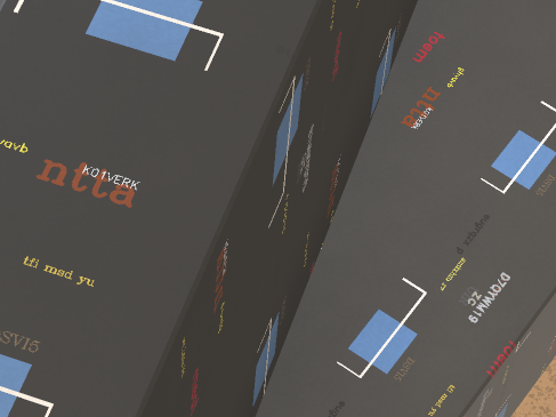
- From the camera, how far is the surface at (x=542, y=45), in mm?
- 635 millimetres
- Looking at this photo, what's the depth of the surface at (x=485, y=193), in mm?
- 613 millimetres
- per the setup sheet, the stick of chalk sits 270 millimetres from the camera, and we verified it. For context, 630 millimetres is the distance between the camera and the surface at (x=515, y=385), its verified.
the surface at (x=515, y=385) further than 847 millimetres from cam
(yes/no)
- no
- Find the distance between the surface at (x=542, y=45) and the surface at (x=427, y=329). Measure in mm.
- 86 millimetres
